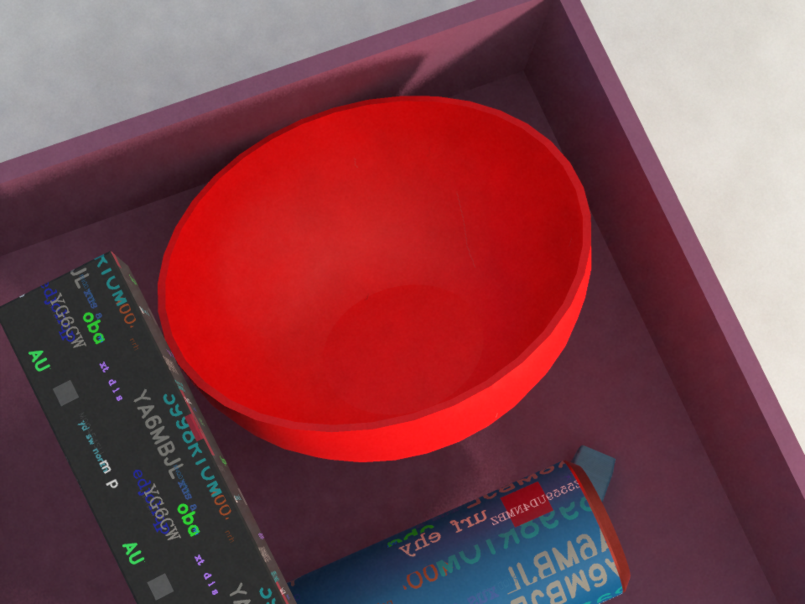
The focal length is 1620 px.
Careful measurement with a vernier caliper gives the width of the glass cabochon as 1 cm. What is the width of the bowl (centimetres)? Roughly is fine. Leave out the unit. 16
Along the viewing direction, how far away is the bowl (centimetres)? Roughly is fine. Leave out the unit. 66
